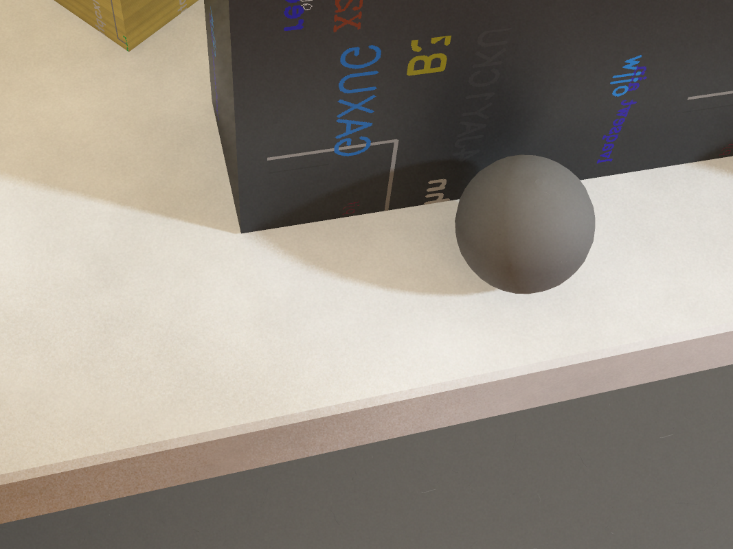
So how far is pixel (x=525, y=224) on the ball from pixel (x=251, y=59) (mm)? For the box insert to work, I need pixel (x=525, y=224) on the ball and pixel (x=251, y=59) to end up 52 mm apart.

approx. 85 millimeters

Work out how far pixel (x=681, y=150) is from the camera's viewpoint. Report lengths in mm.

approx. 337 millimeters

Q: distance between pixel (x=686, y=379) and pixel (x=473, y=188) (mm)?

approx. 1030 millimeters

